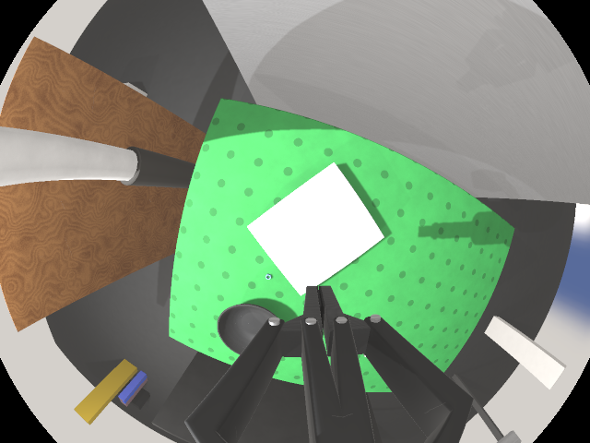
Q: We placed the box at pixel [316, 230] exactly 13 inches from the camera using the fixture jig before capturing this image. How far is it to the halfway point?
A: 6.5 inches.
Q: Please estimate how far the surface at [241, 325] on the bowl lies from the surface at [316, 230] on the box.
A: Approximately 10.6 inches.
